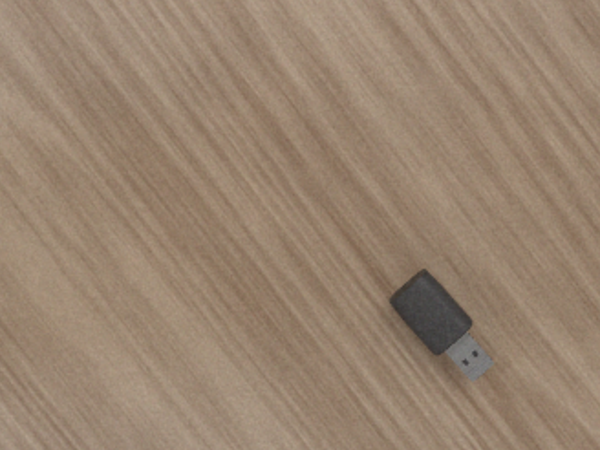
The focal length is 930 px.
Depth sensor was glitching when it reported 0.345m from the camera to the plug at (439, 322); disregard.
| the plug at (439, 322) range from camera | 0.253m |
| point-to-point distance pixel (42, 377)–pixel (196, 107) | 0.089m |
